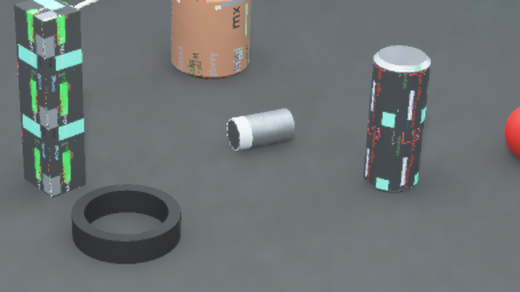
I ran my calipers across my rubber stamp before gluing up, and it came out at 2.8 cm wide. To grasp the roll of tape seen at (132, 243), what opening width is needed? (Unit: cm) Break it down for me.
Depth ≈ 123.0 cm
Edge pixels: (72, 224), (180, 224)
Apparent span = 180 - 72 = 108 px
Focal length ≈ 1390 px
Actual span = depth * apparent span / focal length = 123.0 * 108 / 1390 = 9.6 cm
